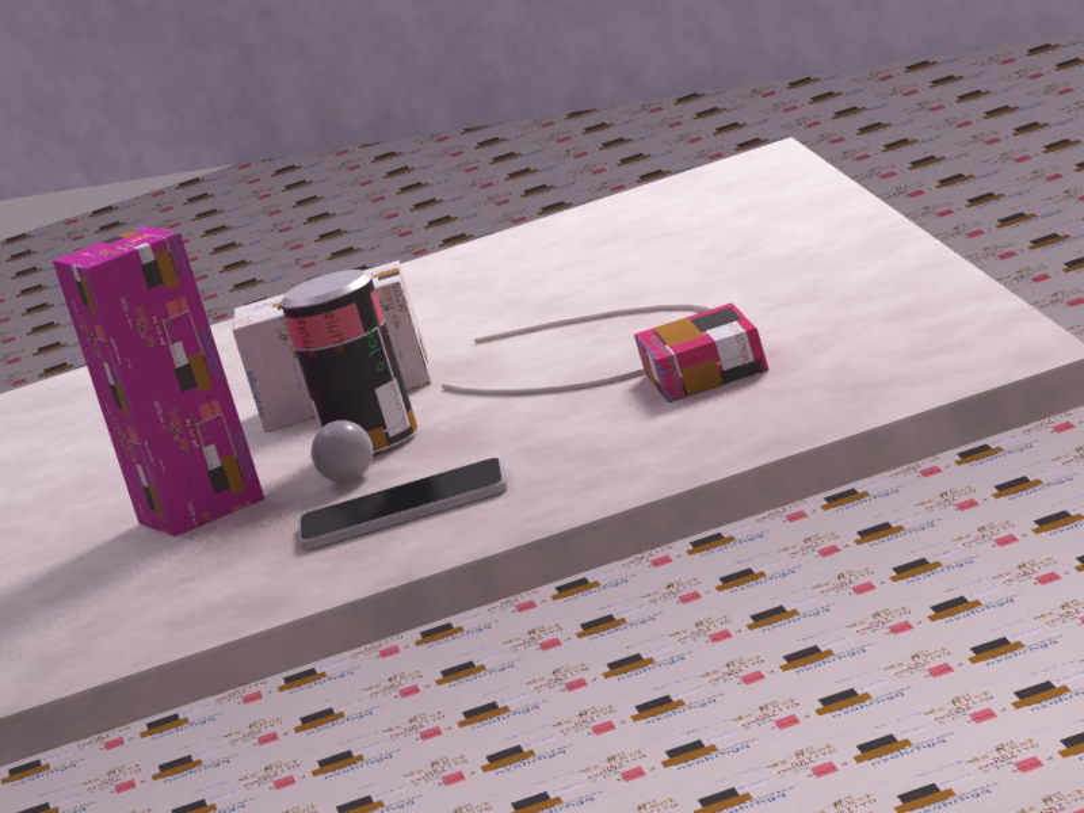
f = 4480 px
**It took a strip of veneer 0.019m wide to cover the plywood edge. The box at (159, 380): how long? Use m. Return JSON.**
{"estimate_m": 0.21}

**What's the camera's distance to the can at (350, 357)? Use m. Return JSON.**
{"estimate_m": 3.11}

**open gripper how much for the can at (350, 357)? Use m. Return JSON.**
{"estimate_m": 0.06}

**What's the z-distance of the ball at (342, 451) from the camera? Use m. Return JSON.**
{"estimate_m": 3.06}

